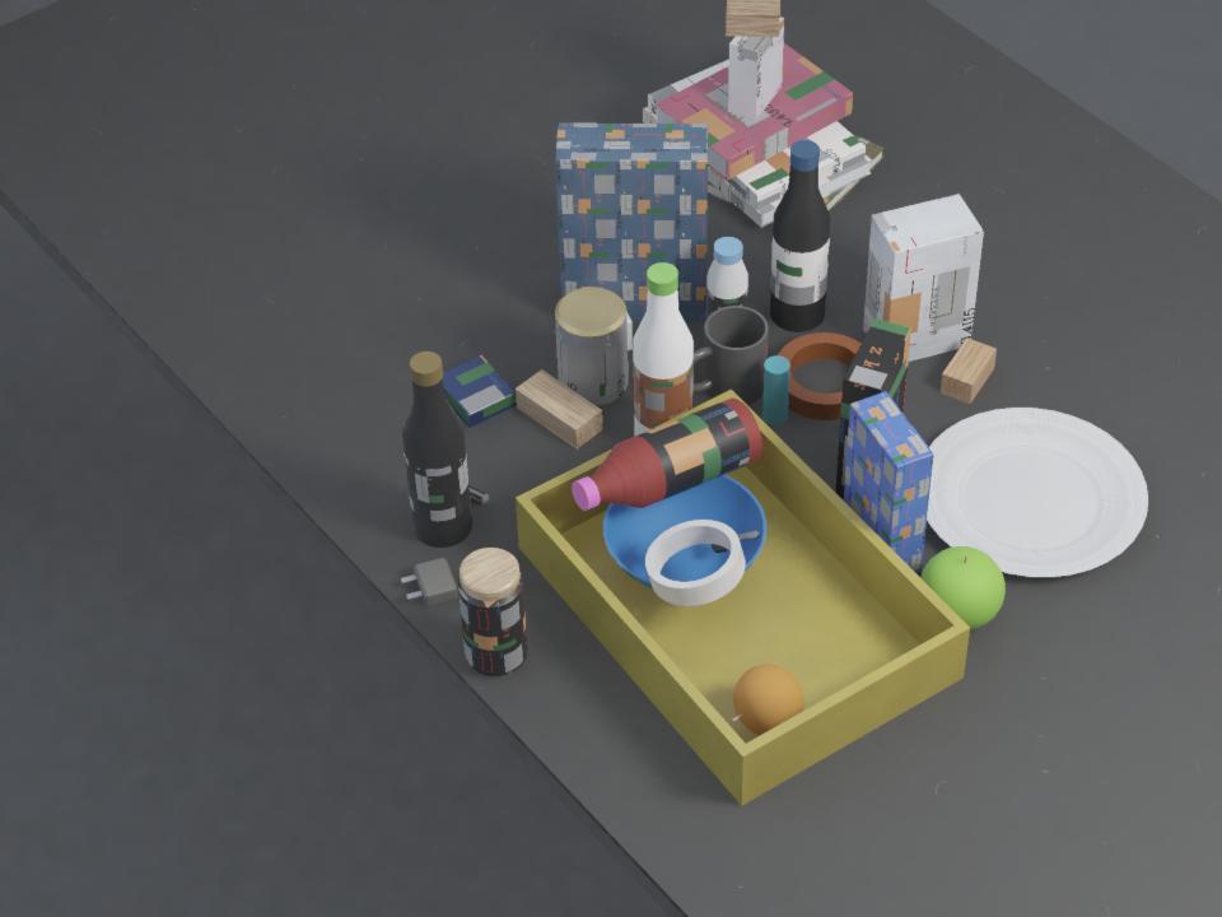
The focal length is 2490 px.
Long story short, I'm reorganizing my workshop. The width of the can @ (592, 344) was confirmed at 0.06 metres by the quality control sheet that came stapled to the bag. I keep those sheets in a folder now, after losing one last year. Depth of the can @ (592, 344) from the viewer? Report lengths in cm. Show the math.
Actual size = 6.0 cm, as given
Endpoints: (557, 347), (627, 345)
Size in pixels = sqrt((627 - 557)^2 + (347 - 345)^2) = 70 px
Depth = focal length * actual size / size in pixels = 2490 * 6.0 / 70 = 213.4 cm
